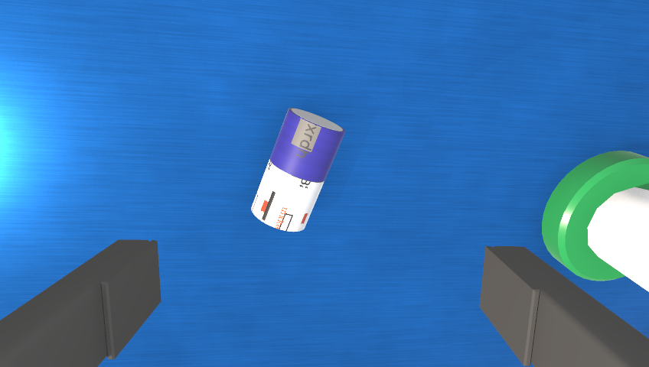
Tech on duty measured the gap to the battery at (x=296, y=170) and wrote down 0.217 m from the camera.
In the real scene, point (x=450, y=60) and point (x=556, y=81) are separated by 0.07 m, point to point.
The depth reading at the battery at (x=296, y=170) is 0.217 m.
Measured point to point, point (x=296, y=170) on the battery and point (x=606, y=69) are 0.201 m apart.
